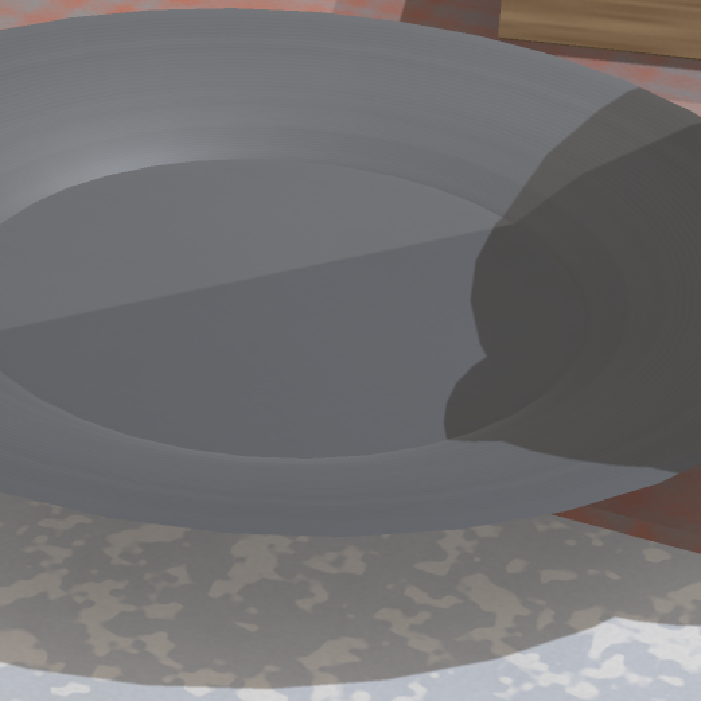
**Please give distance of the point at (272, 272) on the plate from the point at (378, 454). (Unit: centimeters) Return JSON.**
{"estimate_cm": 5}

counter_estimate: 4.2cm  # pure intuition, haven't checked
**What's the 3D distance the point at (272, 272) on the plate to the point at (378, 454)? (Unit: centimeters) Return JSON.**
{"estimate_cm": 5}

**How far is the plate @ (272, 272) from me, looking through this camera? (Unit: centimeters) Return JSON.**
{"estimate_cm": 39}

